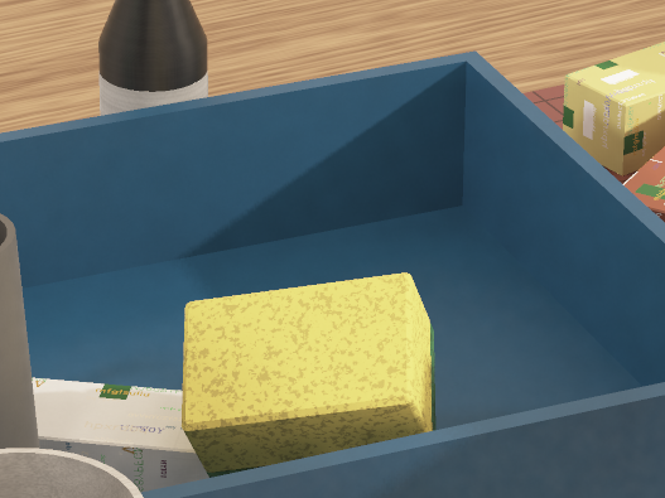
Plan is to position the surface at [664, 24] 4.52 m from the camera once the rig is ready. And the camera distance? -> approximately 3.69 m
